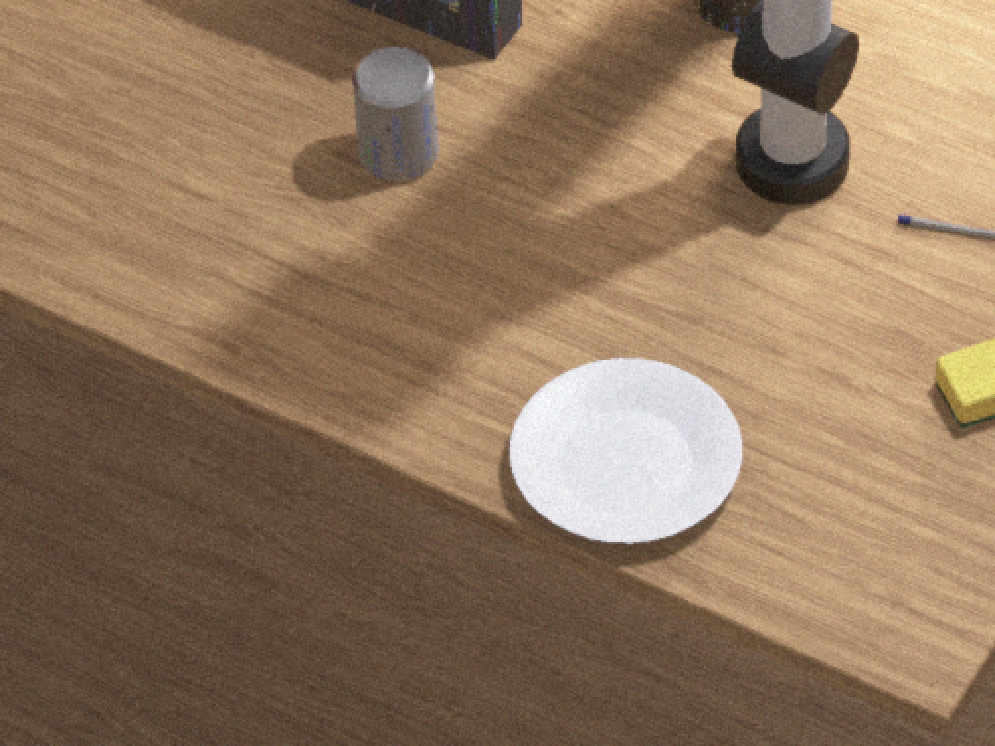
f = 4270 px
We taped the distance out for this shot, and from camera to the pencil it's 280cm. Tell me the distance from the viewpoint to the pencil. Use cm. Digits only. 280
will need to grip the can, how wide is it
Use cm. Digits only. 5
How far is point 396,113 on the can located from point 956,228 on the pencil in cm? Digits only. 37
